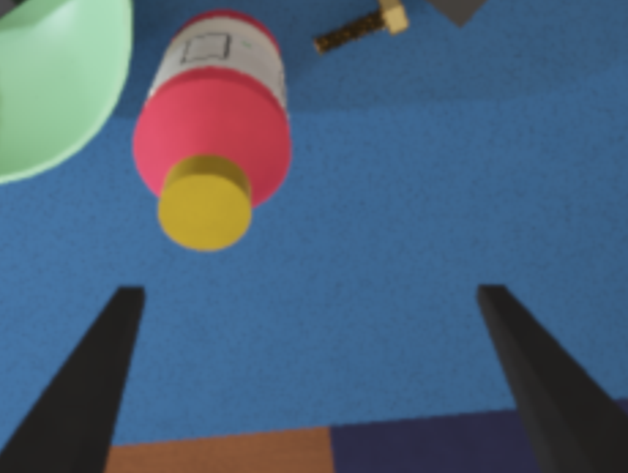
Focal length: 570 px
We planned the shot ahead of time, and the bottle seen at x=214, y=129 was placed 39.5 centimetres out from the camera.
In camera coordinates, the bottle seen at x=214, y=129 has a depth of 39.5 centimetres.
